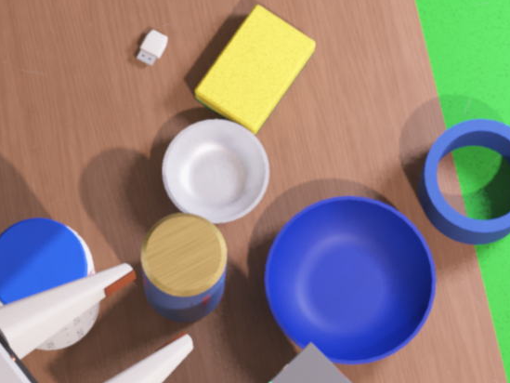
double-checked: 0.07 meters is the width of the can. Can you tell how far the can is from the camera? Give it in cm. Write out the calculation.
True span ≈ 7.0 cm (given)
Endpoints: (142, 267), (225, 267)
Apparent span = 225 - 142 = 83 px
Focal length ≈ 2010 px
Distance = focal length · true span / apparent span = 2010 · 7.0 / 83 = 169.5 cm
